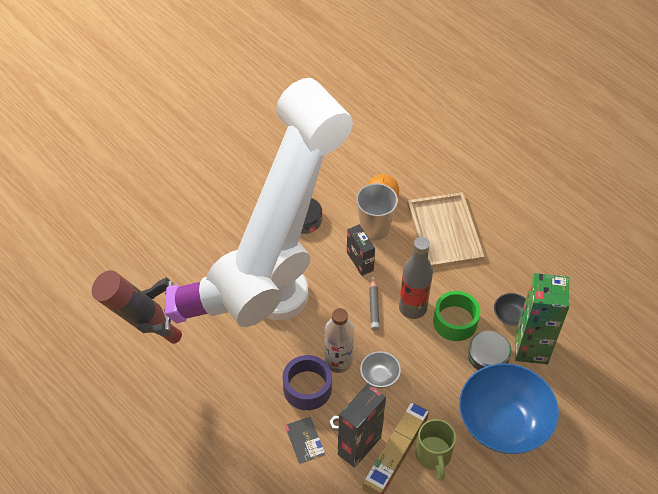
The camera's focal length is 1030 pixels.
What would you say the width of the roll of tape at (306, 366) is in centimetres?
10 centimeters

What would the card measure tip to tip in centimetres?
8 centimeters

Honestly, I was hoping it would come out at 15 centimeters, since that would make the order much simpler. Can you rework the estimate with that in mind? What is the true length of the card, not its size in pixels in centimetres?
8 centimeters

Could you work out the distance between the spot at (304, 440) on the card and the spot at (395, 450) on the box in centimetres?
18 centimeters

